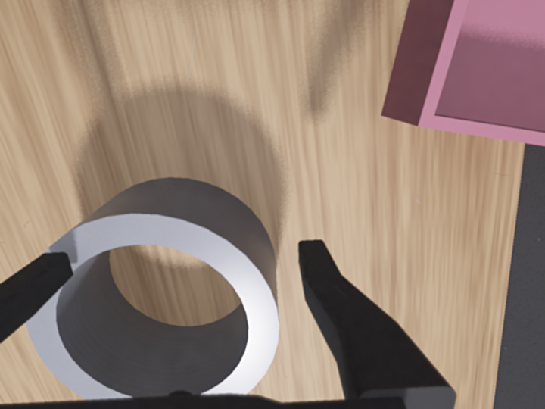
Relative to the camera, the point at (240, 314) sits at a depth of 17.7 centimetres.
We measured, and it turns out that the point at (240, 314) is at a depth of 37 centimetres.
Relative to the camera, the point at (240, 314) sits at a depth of 37 centimetres.
